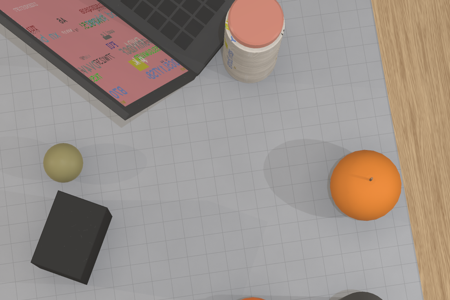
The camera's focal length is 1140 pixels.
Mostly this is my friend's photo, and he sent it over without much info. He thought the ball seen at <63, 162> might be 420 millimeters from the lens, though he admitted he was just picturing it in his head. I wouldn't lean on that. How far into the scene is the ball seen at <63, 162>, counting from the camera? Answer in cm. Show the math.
True span ≈ 4.1 cm
Edges: (49, 176), (77, 148)
Apparent span = √((77 - 49)² + (176 - 148)²) = 40 px
Depth = focal length · true span / apparent span = 1140 · 4.1 / 40 = 116.8 cm
